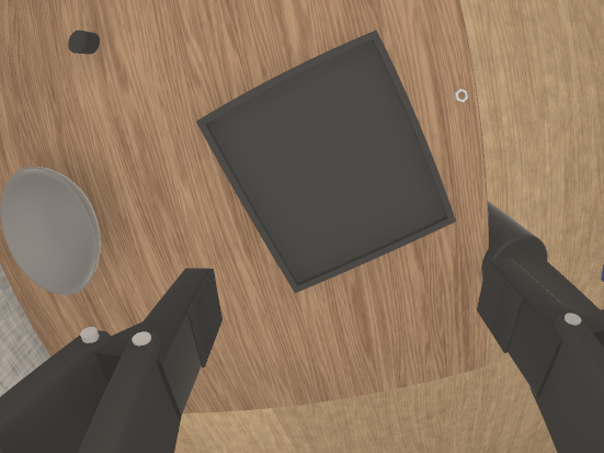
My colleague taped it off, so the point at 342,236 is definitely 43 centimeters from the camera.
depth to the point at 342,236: 43 centimeters
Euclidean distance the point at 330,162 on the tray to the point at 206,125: 14.6 centimeters
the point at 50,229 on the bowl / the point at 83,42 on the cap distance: 27.3 centimeters
